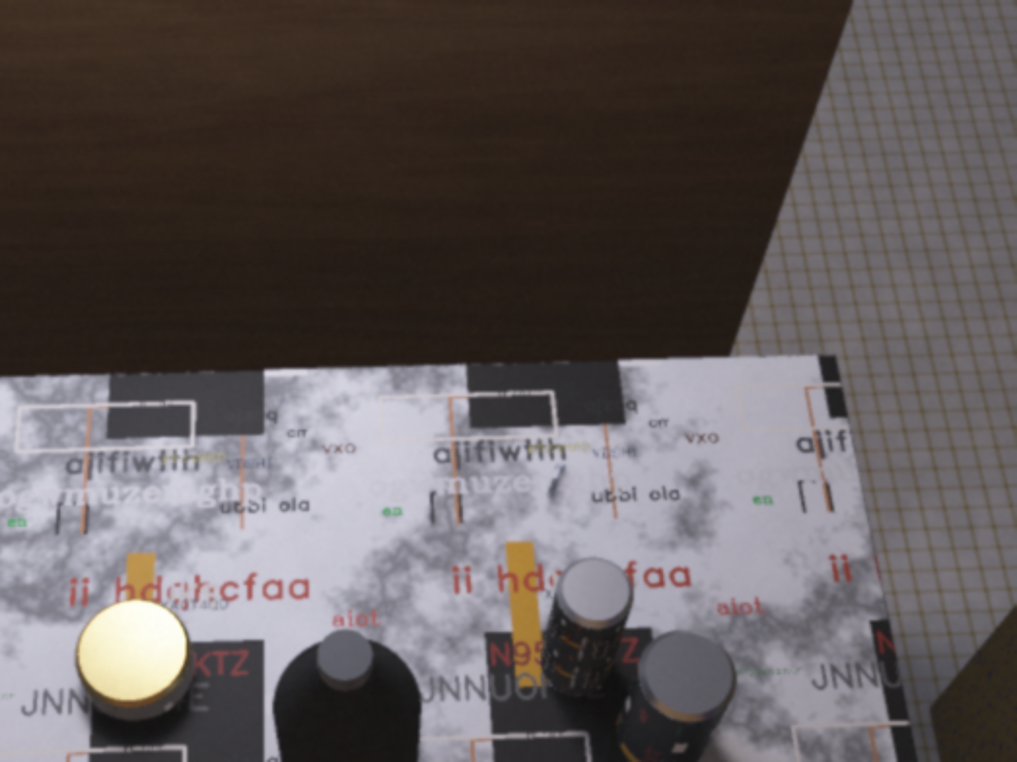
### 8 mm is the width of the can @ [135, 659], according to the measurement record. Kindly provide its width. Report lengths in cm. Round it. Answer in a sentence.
About 8 cm, going by the photo. Is 8 mm a typo?

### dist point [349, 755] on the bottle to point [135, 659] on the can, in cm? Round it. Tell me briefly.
Close to 30 cm.

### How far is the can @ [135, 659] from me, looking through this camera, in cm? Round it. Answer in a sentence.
I'd estimate 118 cm.

